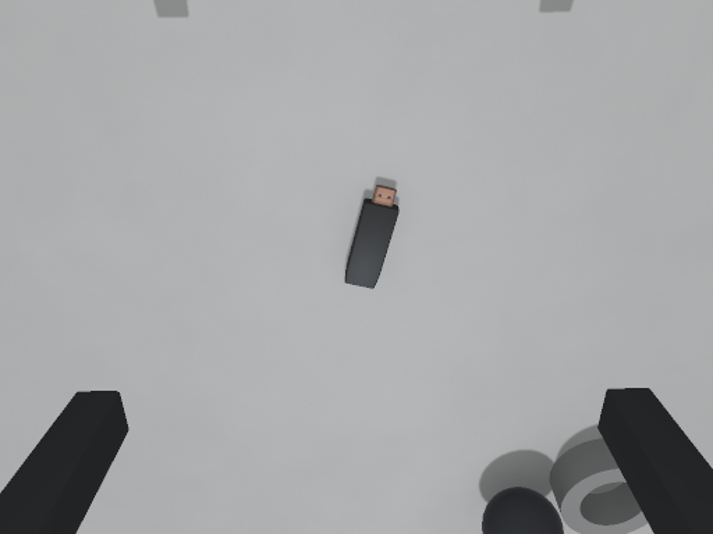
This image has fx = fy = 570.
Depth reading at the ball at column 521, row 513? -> around 27.2 centimeters
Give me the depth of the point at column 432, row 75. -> around 19.7 centimeters
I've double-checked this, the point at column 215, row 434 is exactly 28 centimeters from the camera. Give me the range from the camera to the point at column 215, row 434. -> 28 centimeters
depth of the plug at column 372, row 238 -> around 22.1 centimeters
